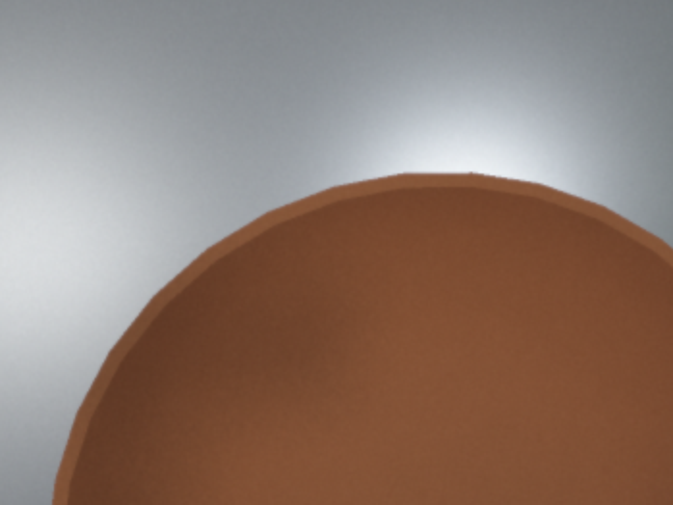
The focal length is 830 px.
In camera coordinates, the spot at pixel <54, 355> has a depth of 8.2 in.
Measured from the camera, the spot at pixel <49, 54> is 8.3 in away.
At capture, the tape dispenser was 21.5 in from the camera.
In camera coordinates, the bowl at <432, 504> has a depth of 7.9 in.
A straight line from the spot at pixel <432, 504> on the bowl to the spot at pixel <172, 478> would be 2.5 in long.
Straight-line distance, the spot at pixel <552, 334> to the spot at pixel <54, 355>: 4.7 in.
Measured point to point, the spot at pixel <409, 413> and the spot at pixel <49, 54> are 4.8 in apart.
